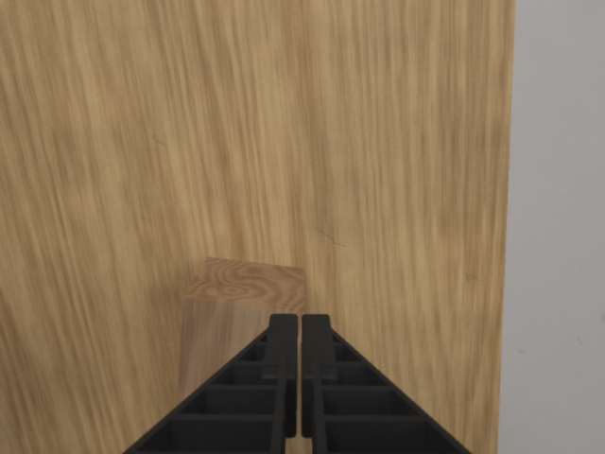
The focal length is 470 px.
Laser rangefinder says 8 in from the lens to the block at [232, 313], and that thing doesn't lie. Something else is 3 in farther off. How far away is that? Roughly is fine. 11 in.
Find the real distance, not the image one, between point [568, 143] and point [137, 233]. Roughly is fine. About 9 in.
